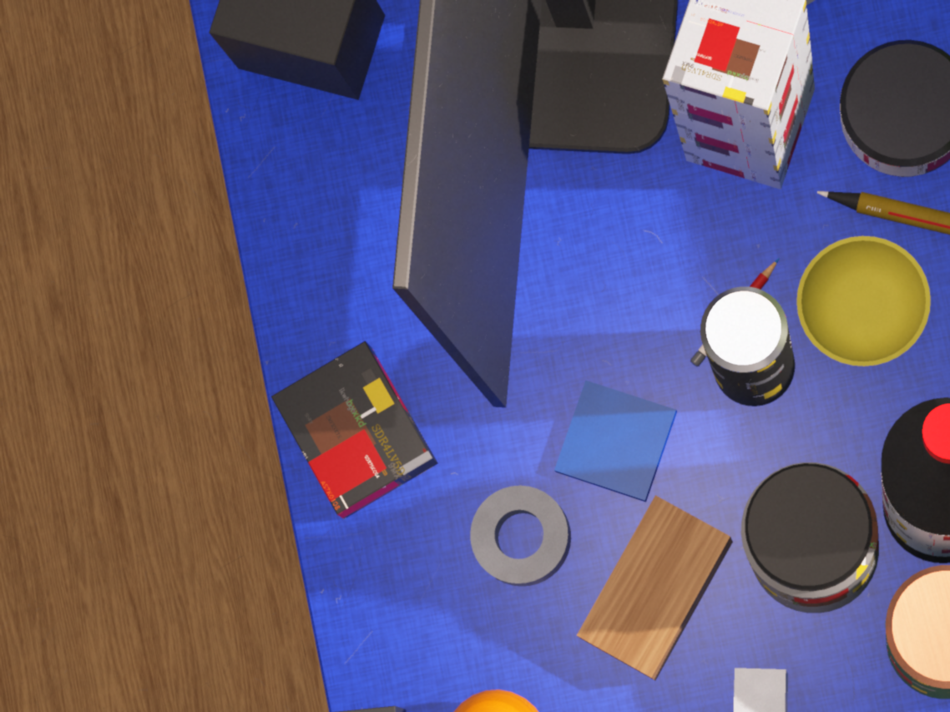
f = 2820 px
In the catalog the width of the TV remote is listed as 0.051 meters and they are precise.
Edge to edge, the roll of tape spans 0.07 meters.
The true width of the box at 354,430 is 0.07 meters.
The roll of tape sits 1.82 meters from the camera.
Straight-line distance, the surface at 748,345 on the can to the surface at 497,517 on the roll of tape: 0.22 meters.
